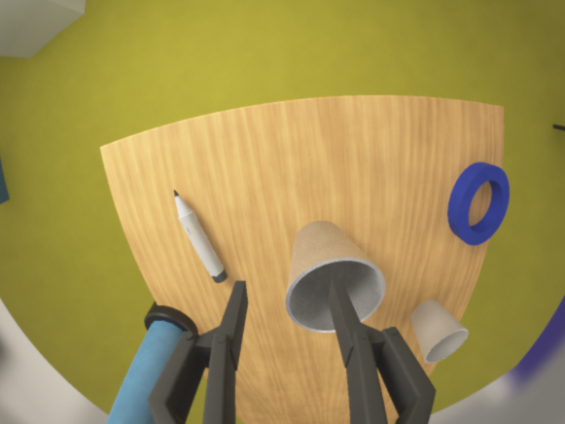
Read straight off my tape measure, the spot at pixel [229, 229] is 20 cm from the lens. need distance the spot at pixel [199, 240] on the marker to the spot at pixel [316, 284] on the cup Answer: about 10.6 cm
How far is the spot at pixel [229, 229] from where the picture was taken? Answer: 20 cm
